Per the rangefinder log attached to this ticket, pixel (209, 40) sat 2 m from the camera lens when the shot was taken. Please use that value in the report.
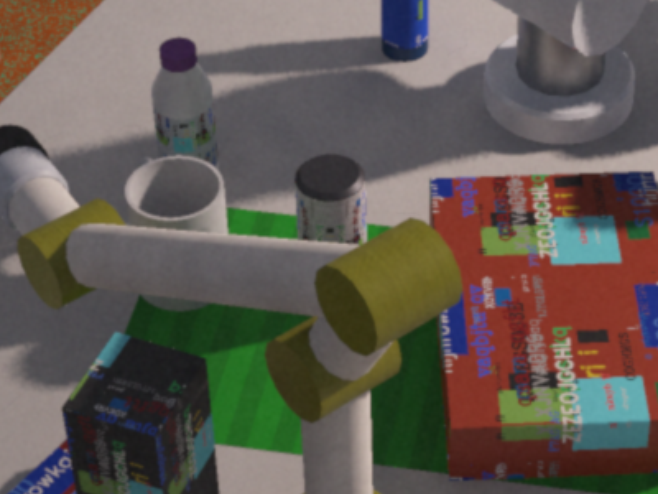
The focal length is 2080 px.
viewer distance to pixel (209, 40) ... 2 m.
